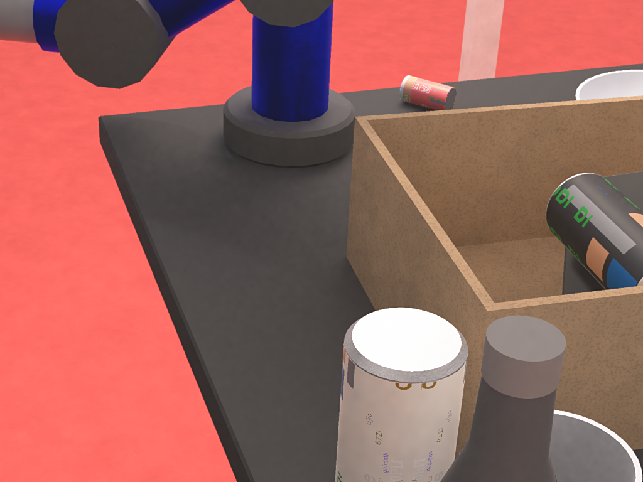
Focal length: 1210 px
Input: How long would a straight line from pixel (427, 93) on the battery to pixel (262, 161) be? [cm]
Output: around 20.5 cm
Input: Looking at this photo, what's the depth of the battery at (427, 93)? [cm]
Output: around 118 cm
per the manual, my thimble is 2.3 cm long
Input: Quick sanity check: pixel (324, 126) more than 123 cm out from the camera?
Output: no
